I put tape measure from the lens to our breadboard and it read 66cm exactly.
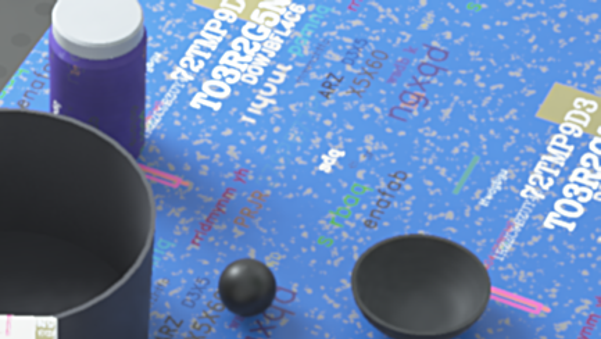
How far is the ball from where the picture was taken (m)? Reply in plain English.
Roughly 2.36 m from the viewpoint.

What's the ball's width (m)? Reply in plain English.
It measures about 0.04 m.

